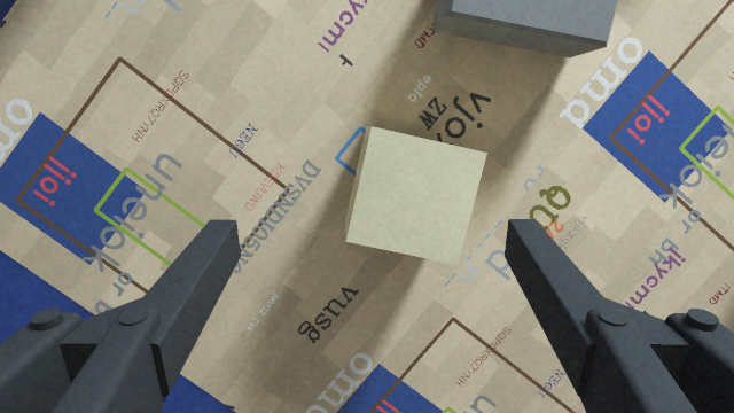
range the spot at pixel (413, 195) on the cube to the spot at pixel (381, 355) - 88 millimeters
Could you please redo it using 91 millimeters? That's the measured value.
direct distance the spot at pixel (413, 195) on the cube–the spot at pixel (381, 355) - 91 millimeters
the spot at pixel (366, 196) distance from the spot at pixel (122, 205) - 111 millimeters
